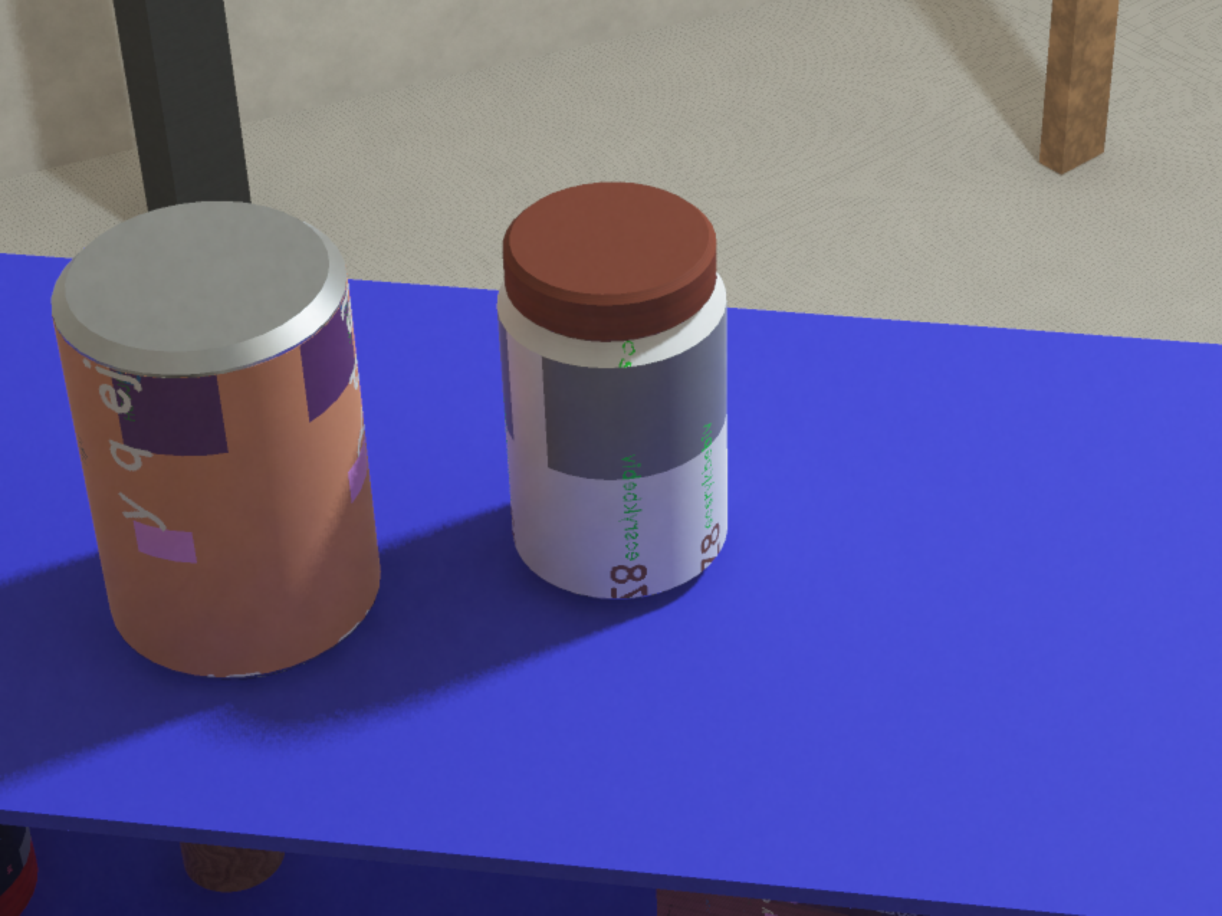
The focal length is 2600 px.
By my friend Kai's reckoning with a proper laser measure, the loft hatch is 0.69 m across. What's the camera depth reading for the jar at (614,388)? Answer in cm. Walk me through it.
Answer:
Actual size ≈ 11.4 cm
Endpoints: (609, 183), (616, 598)
Apparent size = sqrt((616 - 609)^2 + (598 - 183)^2) = 415 px
Distance = focal length * actual size / apparent size = 2600 * 11.4 / 415 = 71.4 cm
